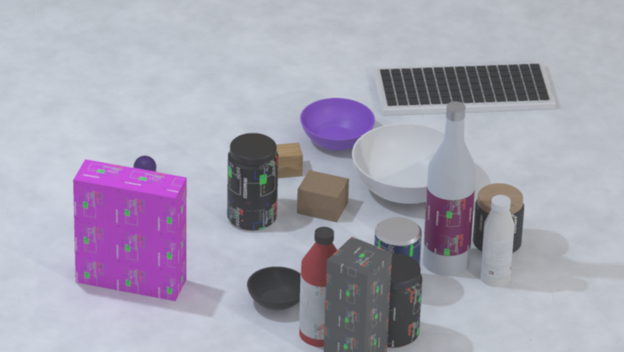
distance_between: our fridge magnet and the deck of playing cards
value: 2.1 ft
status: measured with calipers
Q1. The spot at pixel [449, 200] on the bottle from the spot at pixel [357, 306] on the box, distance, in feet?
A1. 1 ft.

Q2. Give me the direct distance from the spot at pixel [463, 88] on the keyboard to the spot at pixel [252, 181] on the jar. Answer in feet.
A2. 1.8 ft.

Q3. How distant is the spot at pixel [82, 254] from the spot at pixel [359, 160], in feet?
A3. 1.8 ft.

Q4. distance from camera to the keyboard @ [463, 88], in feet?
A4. 17.4 ft.

